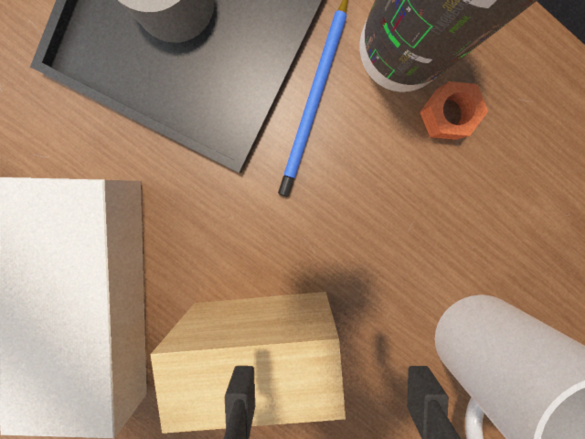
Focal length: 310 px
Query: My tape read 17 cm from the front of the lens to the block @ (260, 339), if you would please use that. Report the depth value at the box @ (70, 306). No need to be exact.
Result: 19 cm
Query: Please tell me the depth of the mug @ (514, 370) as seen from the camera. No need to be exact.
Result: 16 cm
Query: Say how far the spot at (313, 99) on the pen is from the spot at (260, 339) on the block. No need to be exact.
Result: 16 cm
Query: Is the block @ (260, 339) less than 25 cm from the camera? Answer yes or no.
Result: yes
